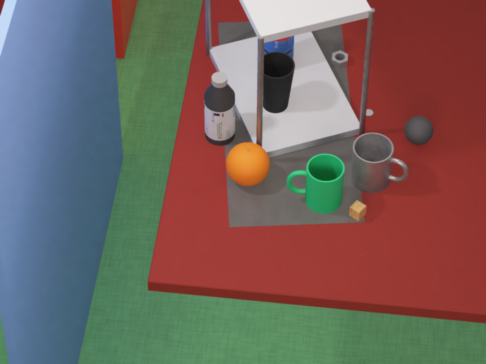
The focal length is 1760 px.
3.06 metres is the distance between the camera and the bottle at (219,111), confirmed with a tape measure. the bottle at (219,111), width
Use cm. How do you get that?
Distance from the camera: about 306.0 cm, as given
Edges: (204, 108), (234, 108)
Size in the image = 234 - 204 = 30 px
Physical size = distance from the camera * size in the image / focal length = 306.0 * 30 / 1760 = 5.2 cm
